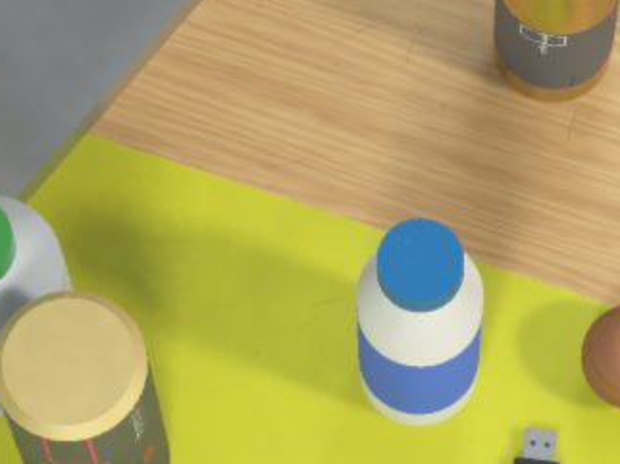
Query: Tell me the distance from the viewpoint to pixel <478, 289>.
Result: 1.204m
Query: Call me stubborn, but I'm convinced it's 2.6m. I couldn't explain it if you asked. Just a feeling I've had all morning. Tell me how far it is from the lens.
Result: 1.204m
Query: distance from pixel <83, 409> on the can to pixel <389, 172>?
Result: 0.214m
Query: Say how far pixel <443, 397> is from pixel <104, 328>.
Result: 0.155m
